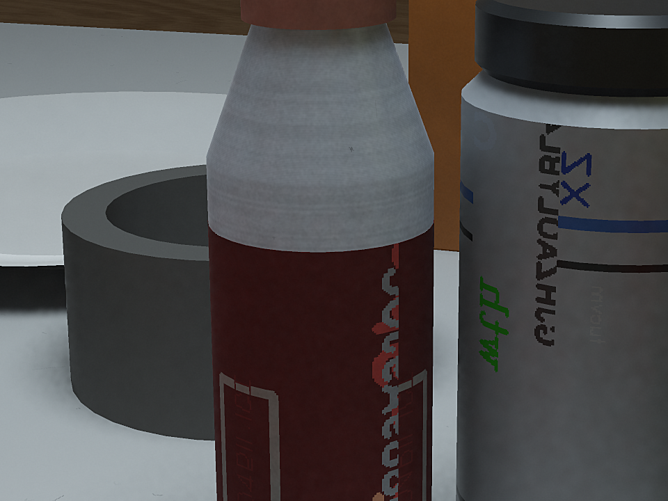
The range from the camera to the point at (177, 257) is 16.3 inches.
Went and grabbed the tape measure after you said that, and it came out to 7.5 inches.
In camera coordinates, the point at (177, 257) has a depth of 7.5 inches.
